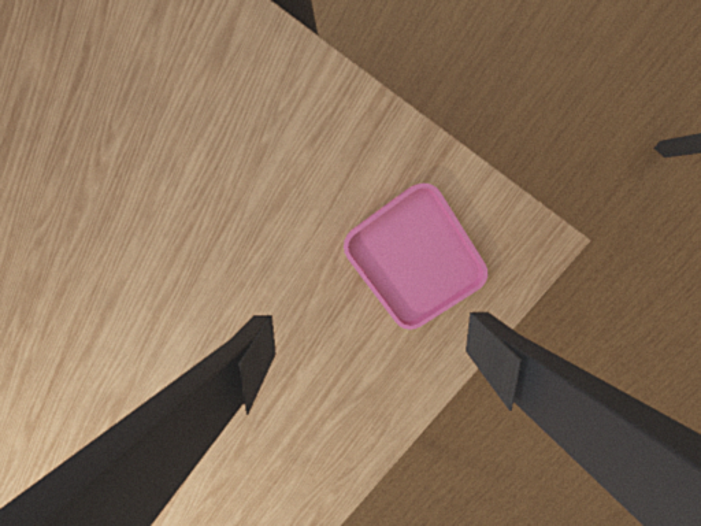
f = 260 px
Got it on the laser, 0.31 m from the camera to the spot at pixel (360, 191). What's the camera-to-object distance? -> The stated value is 0.31 m.
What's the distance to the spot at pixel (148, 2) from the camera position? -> 0.265 m from the camera.
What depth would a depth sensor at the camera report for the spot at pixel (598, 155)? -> It's 0.94 m away.
